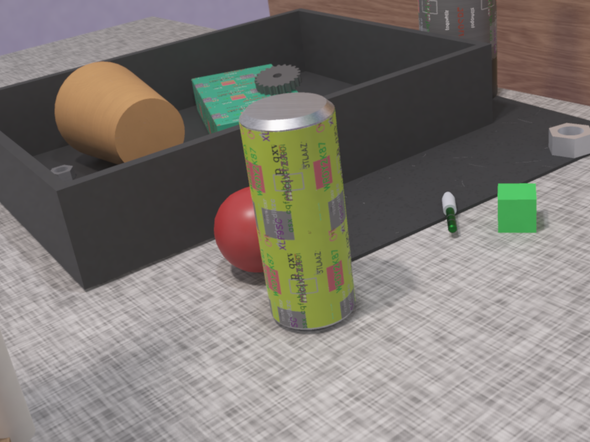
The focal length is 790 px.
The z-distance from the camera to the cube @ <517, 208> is 21.2 in.
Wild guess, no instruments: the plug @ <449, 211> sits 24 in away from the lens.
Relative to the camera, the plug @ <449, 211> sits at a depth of 22.3 in.
